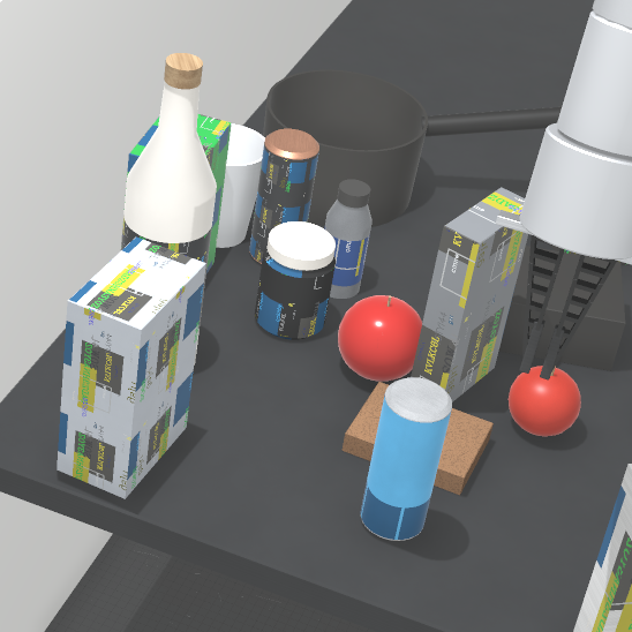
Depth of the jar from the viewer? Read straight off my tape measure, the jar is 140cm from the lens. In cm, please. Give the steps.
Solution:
Distance ≈ 140.0 cm, as given
So the depth is 140.0 cm.
